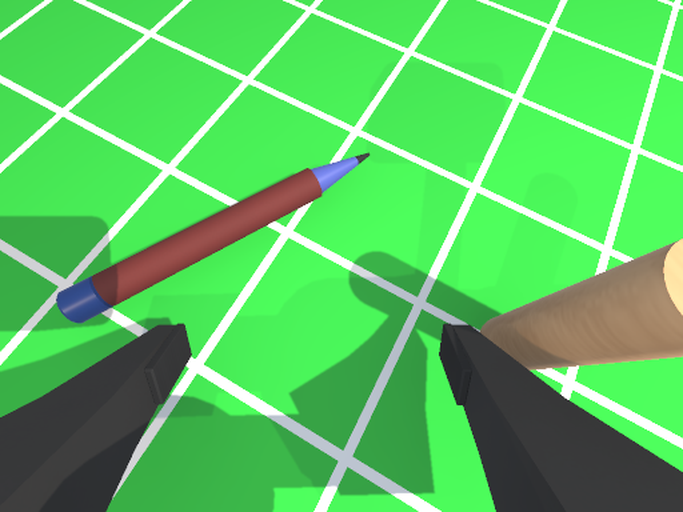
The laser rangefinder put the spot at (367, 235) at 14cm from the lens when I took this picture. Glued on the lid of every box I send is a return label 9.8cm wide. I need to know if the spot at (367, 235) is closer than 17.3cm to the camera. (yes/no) Yes.
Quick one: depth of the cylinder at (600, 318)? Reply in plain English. The cylinder at (600, 318) has a depth from the camera of 7.1cm.
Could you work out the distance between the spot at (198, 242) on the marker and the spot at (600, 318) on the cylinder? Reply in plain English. In the real scene, the spot at (198, 242) on the marker and the spot at (600, 318) on the cylinder are separated by 11.7cm, point to point.
